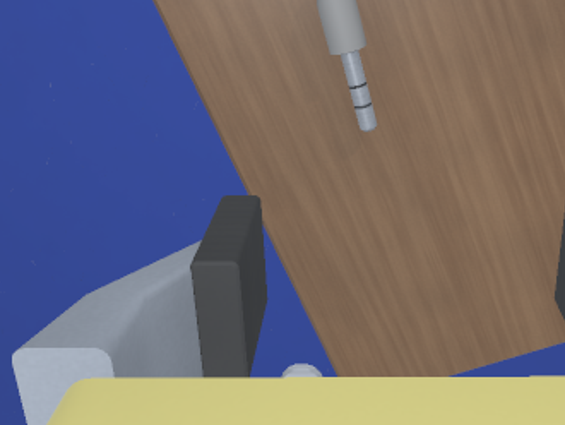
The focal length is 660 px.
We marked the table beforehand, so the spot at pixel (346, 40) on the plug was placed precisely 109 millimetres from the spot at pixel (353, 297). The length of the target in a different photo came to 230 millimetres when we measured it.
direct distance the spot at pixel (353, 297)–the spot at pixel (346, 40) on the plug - 109 millimetres
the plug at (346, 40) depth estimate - 215 millimetres
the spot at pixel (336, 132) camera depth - 243 millimetres
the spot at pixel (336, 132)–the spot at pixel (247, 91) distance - 36 millimetres
